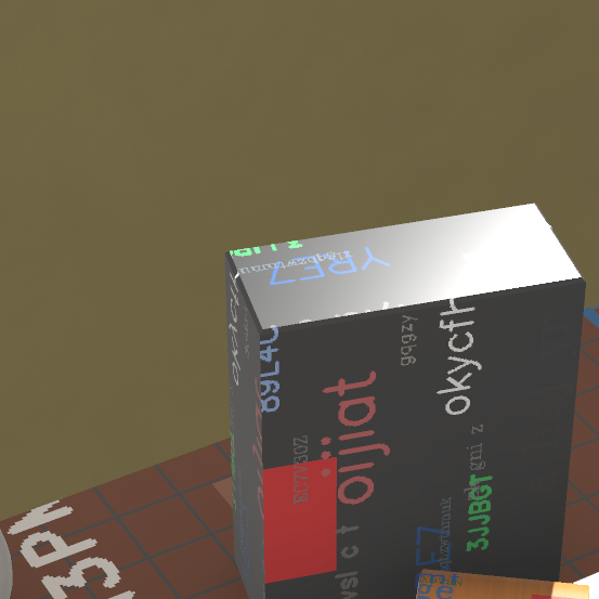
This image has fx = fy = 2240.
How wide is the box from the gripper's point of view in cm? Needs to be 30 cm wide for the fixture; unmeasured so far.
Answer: 7.3
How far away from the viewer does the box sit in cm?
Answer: 44.4
